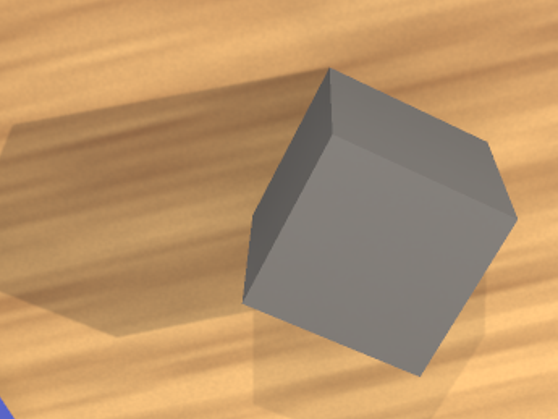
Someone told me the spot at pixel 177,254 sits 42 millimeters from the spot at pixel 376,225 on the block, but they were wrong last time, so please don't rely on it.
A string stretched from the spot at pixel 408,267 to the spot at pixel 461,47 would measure 40 millimeters.
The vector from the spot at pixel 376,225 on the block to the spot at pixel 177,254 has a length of 49 millimeters.
